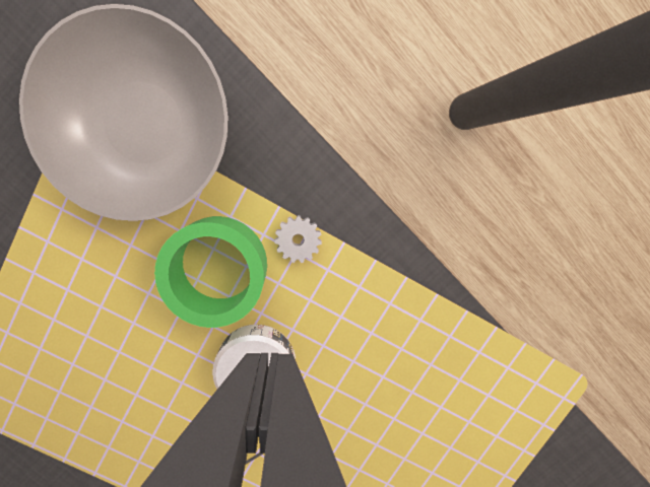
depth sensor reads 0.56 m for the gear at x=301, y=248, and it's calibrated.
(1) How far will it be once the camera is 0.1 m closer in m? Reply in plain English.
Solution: It works out to 0.46 m.
